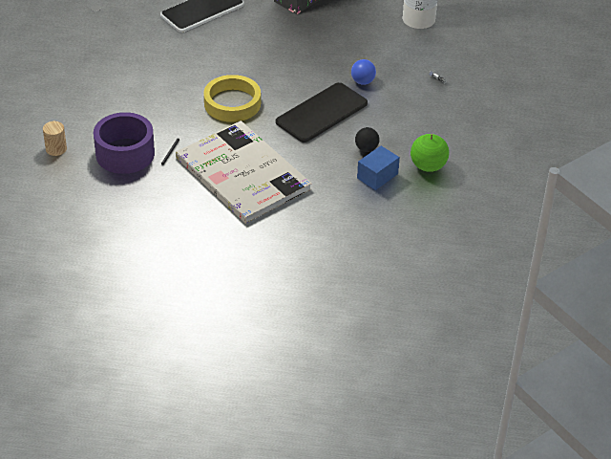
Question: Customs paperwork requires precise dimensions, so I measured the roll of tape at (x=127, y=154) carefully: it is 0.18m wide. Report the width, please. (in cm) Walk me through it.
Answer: Actual span: about 18.0 cm, as given
So the width is 18.0 cm.
